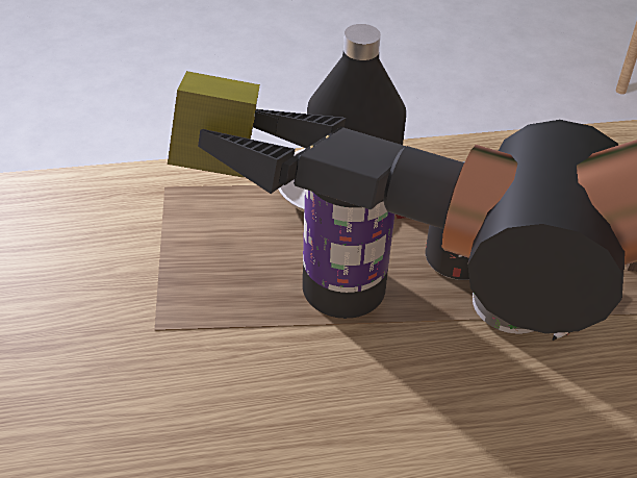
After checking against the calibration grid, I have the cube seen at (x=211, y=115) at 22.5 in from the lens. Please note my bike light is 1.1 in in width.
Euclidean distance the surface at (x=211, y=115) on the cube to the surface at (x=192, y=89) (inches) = 0.8
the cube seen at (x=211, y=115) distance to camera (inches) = 22.5
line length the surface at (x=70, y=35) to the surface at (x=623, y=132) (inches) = 54.8
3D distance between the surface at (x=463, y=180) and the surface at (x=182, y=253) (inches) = 14
